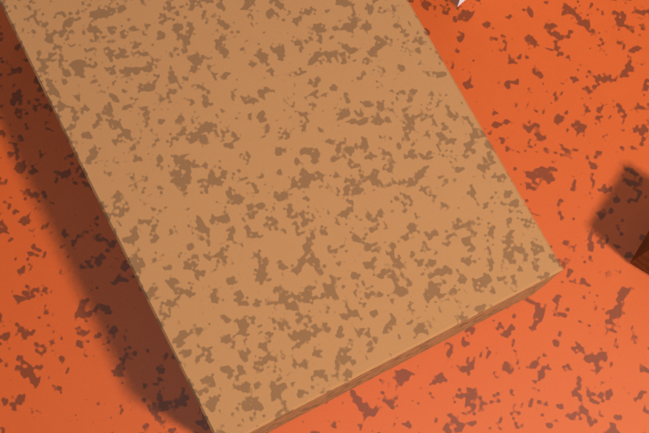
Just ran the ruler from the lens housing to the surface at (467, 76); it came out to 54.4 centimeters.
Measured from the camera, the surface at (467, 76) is 54.4 centimeters away.
